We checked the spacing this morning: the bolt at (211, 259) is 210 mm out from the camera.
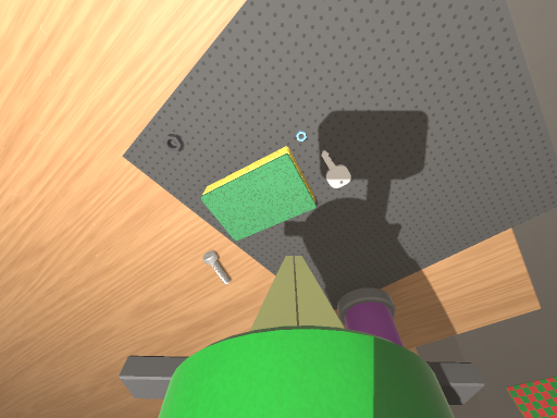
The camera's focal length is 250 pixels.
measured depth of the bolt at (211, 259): 210 mm
